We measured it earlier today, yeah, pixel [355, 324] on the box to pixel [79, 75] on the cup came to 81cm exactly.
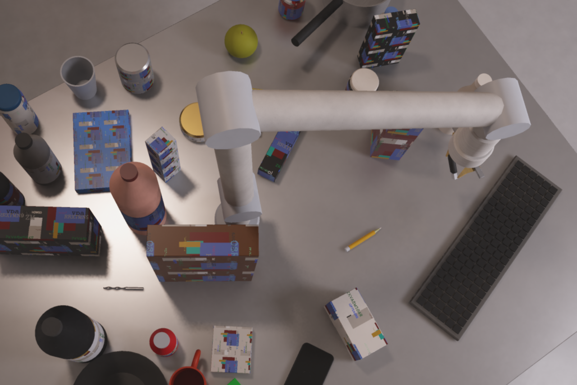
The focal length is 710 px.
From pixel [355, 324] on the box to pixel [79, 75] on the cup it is 81cm.
